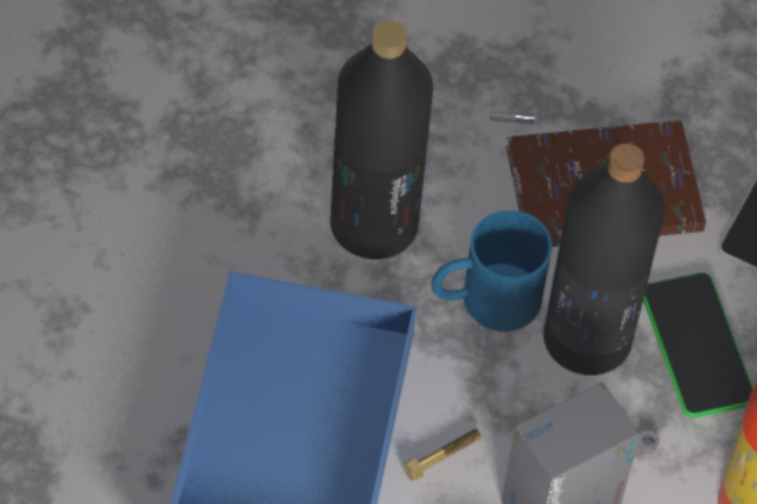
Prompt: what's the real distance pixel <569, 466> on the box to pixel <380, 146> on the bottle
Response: 0.35 m.

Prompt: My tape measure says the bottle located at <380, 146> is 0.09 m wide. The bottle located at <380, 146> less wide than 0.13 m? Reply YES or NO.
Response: YES.

